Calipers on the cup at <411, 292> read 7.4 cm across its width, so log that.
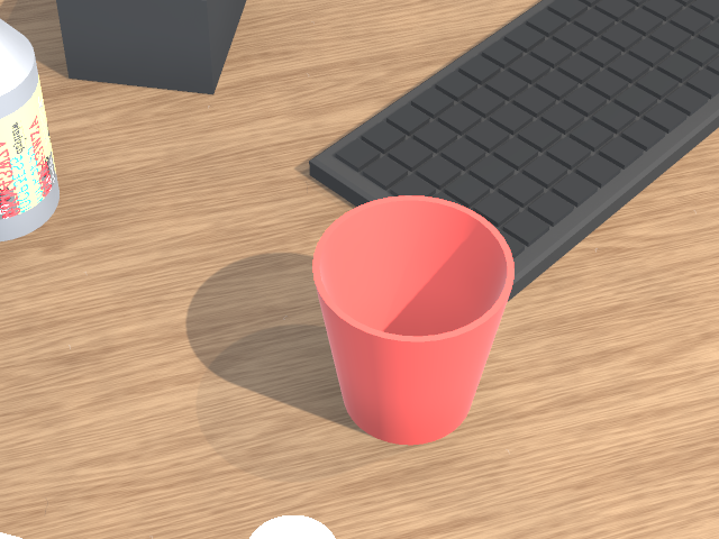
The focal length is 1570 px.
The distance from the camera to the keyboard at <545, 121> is 77.8 cm.
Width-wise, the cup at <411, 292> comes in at 7.4 cm.
